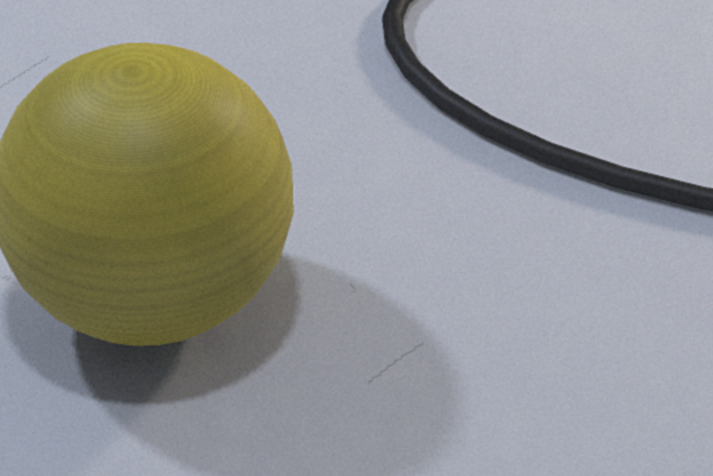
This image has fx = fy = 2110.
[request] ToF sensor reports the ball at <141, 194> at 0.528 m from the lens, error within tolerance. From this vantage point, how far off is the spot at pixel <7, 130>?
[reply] 0.554 m
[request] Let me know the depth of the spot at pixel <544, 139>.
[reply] 0.642 m
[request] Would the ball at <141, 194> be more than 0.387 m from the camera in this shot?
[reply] Yep
